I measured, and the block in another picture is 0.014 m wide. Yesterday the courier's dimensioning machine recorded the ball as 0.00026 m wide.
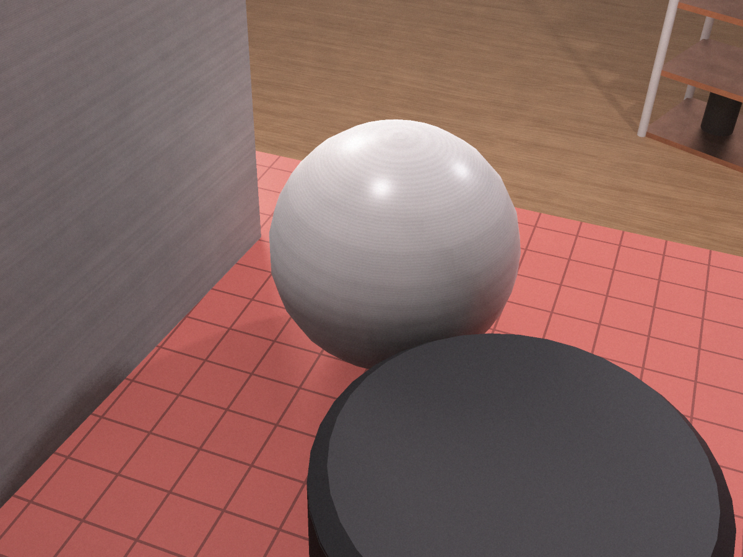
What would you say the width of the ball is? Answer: 0.00026 m can't be right. It looks like about 0.063 m.
